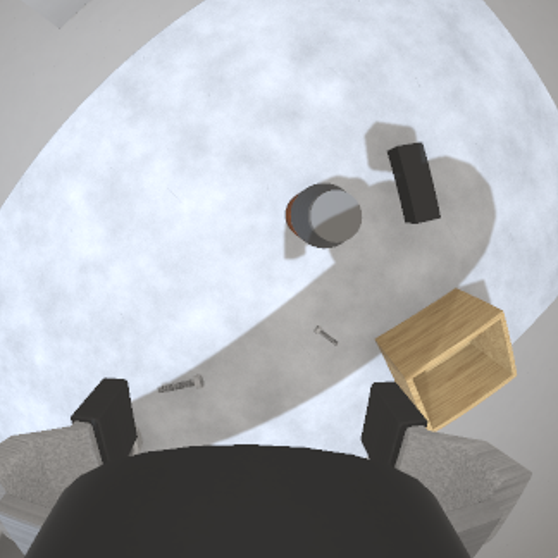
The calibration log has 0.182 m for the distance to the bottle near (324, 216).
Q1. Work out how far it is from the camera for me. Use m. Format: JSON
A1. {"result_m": 0.182}

